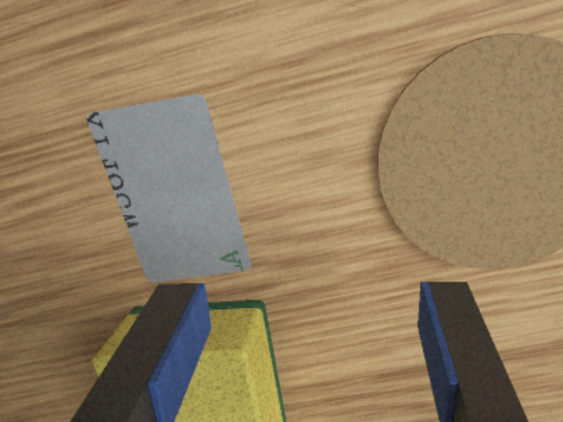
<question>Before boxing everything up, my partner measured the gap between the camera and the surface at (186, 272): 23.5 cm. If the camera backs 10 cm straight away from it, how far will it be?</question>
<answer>33.5 cm.</answer>
